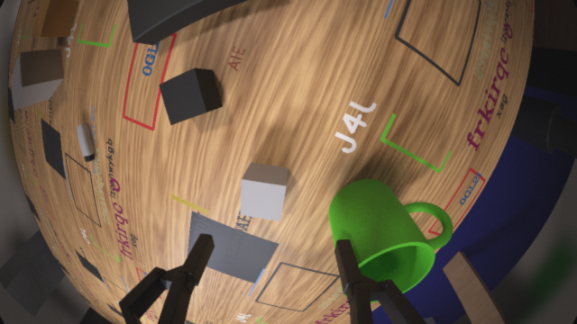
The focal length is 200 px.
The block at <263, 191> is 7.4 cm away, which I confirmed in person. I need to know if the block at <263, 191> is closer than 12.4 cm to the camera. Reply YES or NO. YES.
